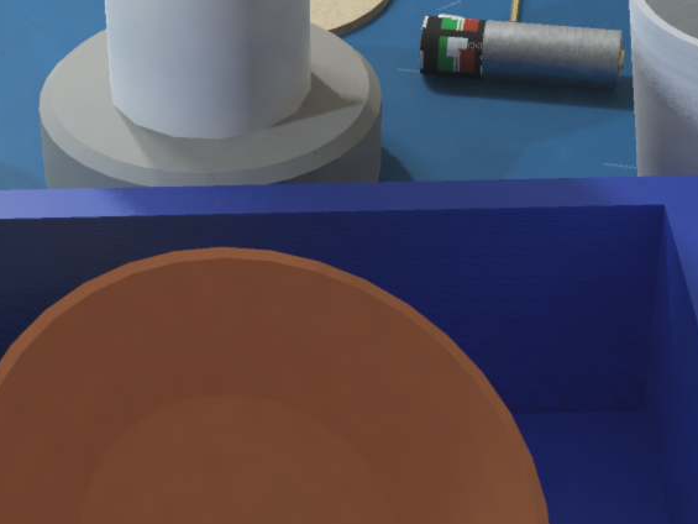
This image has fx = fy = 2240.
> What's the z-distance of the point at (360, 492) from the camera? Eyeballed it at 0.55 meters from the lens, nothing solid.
0.543 meters
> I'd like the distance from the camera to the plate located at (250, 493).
0.534 meters
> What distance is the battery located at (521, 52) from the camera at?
0.784 meters
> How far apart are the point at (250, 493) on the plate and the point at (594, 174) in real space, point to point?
0.255 meters
